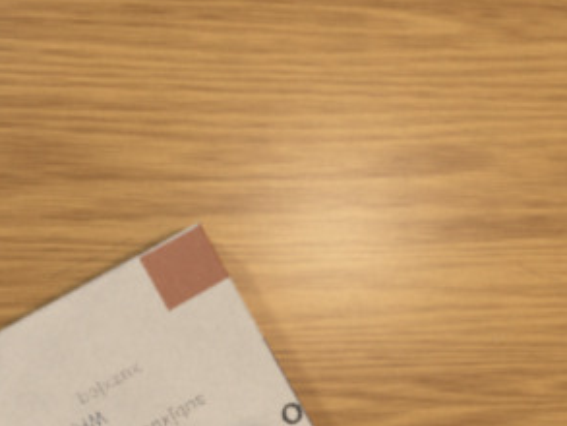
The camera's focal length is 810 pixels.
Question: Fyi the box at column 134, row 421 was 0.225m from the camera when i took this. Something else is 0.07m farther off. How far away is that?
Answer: 0.295m

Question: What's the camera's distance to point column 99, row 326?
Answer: 0.225m

